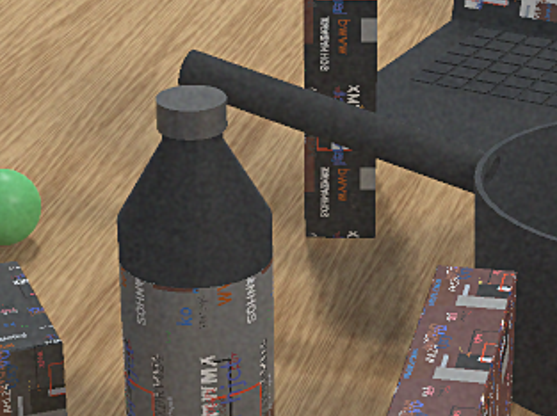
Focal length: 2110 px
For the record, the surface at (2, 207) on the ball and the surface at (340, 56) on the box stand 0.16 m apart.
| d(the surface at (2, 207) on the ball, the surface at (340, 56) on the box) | 0.16 m |
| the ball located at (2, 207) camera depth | 0.91 m |
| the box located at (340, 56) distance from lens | 0.9 m |
